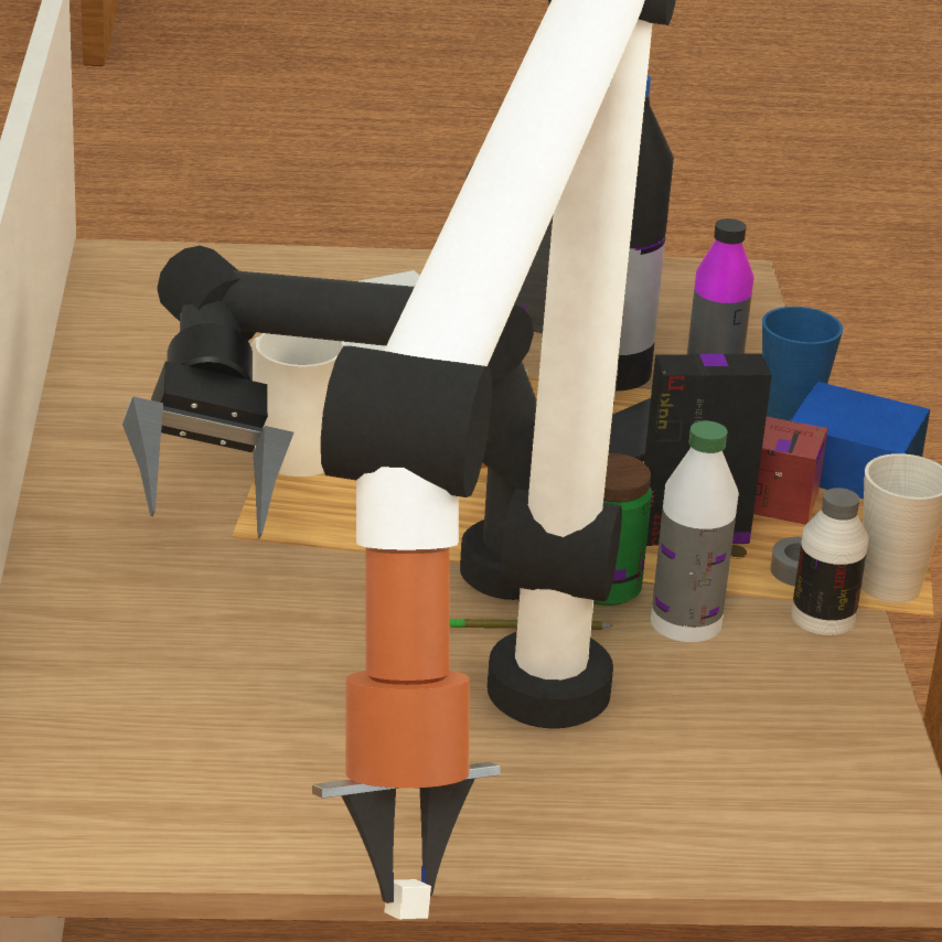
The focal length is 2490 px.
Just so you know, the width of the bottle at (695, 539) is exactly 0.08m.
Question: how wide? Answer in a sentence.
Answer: I'll go with the given 0.08m.

